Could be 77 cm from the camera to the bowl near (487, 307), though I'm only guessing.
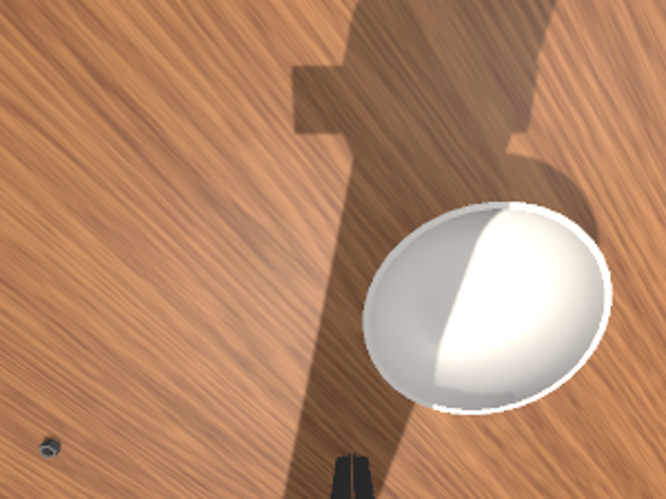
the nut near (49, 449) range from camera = 26.4 cm
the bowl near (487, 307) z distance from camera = 21.1 cm
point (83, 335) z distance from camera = 23.2 cm
